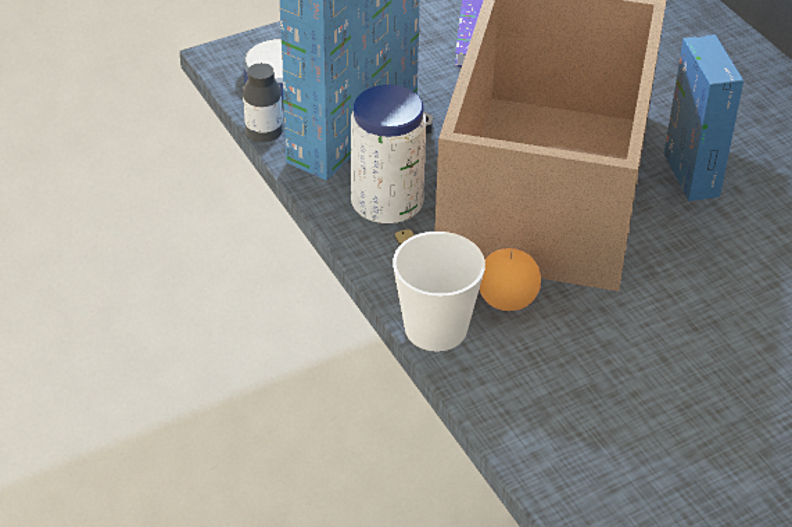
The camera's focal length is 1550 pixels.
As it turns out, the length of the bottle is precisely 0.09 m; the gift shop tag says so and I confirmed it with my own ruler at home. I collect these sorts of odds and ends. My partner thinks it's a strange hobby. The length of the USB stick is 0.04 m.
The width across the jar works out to 0.07 m.
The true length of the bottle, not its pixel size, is 0.09 m.
